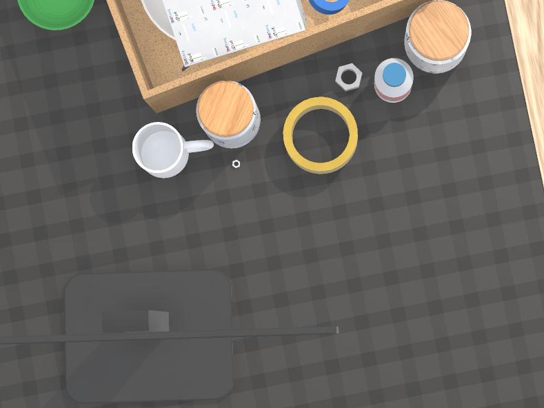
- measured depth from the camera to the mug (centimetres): 277
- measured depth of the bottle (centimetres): 267
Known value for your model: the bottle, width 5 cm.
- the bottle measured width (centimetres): 5
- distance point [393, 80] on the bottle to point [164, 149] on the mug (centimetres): 33
